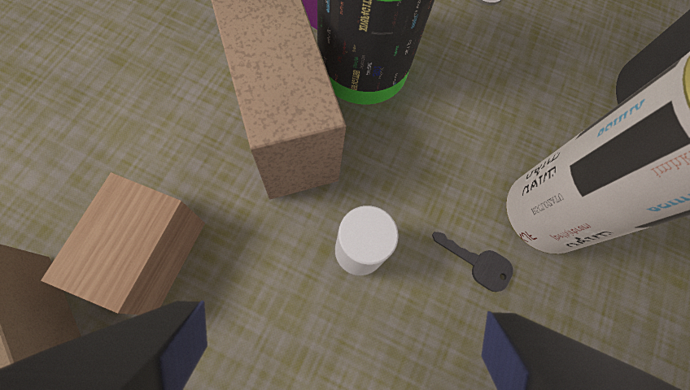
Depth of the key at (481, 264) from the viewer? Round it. Around 23 cm.
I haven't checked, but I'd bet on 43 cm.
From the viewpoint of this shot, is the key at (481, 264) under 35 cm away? Yes.
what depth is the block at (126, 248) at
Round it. Around 18 cm.
